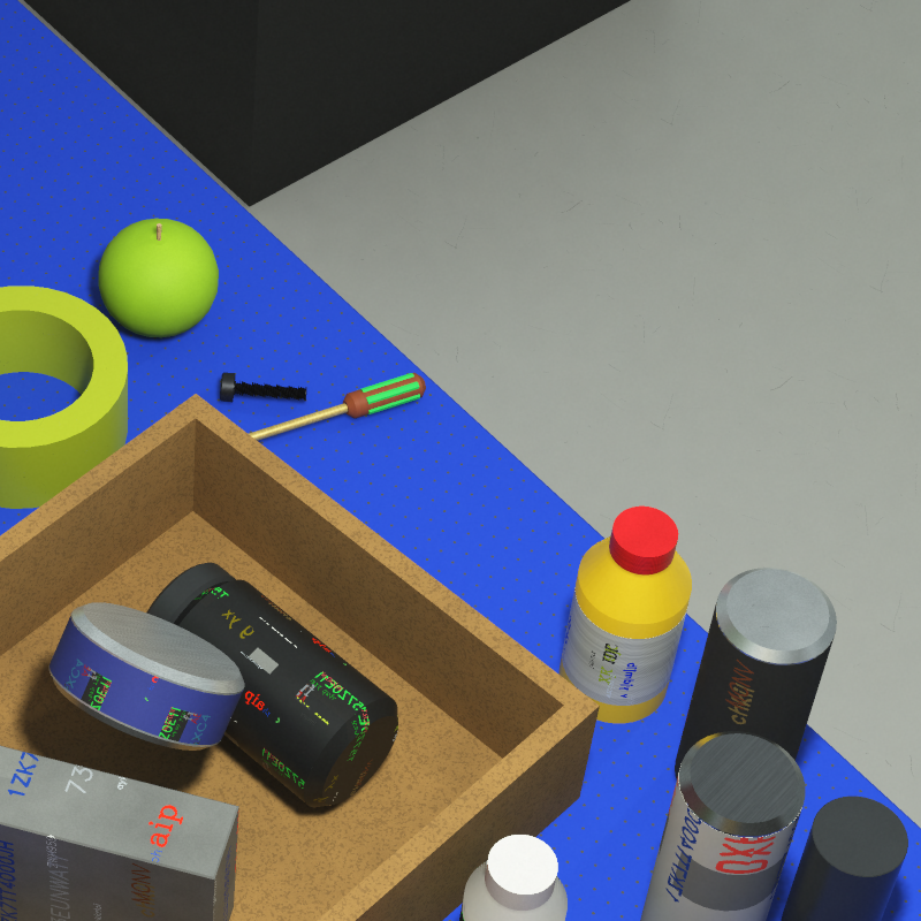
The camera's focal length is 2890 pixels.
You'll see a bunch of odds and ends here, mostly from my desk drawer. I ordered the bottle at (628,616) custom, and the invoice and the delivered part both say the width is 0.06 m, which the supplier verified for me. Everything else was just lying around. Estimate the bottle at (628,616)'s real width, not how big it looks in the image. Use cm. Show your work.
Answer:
Real size = 6.0 cm (given)
Answer: 6.0 cm
